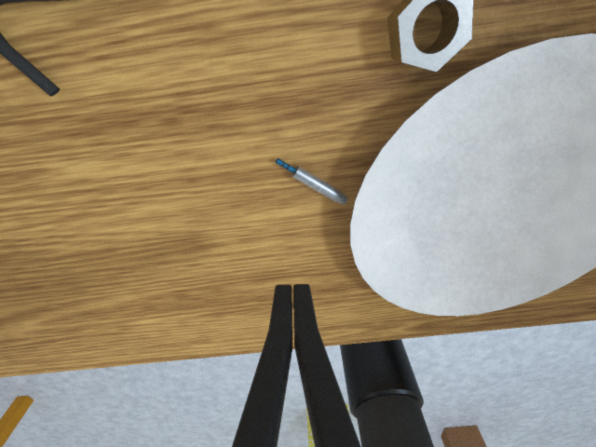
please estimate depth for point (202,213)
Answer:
20.2 centimeters
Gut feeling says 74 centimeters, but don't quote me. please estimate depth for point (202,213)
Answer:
20.2 centimeters
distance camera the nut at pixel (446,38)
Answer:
13.7 centimeters
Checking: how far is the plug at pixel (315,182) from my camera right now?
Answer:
18.2 centimeters
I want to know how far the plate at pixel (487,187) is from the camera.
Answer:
19.2 centimeters
